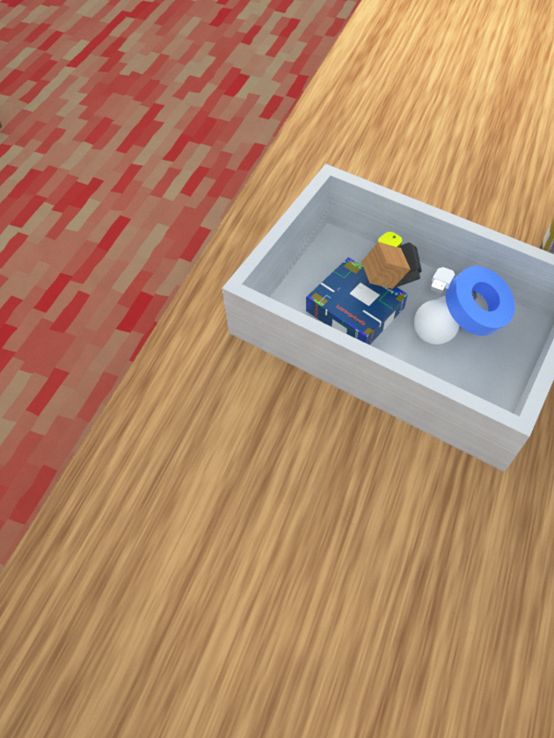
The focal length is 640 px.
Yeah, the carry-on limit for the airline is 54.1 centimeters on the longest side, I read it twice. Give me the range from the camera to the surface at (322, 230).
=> 73.2 centimeters.
